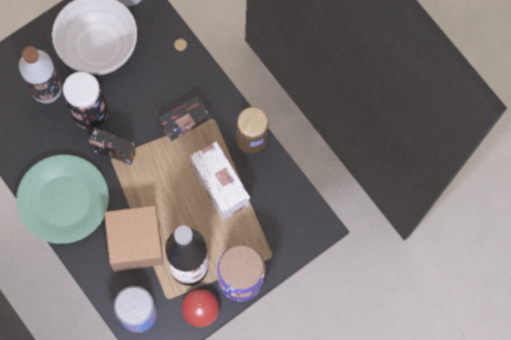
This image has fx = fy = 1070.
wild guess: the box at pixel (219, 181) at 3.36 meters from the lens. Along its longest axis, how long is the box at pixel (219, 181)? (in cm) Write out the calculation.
Distance from the camera: about 211.5 cm
Edges: (201, 150), (237, 211)
Apparent size = sqrt((237 - 201)^2 + (211 - 150)^2) = 71 px
Physical size = distance from the camera * apparent size / focal length = 211.5 * 71 / 1070 = 14.0 cm
